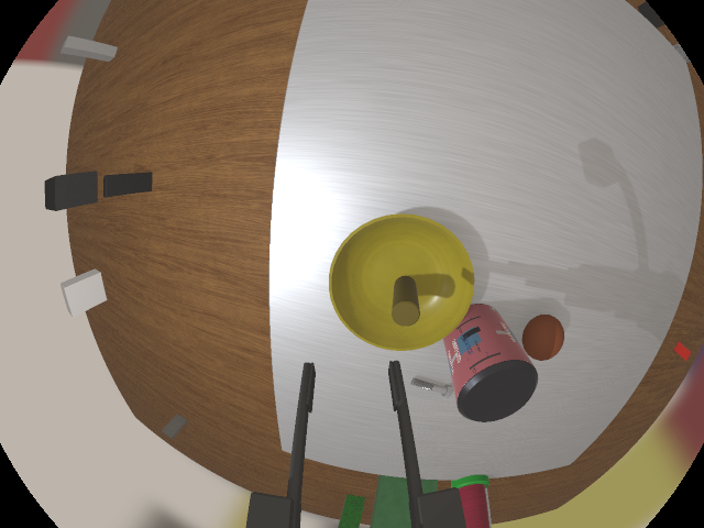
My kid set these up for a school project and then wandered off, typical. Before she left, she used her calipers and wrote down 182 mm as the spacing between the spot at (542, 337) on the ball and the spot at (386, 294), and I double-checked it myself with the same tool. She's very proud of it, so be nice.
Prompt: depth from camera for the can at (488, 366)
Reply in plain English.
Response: Along the camera's viewing axis, the can at (488, 366) is 153 mm out.

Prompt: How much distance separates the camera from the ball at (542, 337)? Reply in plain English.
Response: In camera coordinates, the ball at (542, 337) has a depth of 197 mm.

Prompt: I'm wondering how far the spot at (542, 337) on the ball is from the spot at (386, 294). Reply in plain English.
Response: Going straight from the spot at (542, 337) on the ball to the spot at (386, 294) covers 182 mm.

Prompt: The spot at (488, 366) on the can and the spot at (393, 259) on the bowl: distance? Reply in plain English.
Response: As the crow flies, the spot at (488, 366) on the can to the spot at (393, 259) on the bowl is 139 mm.

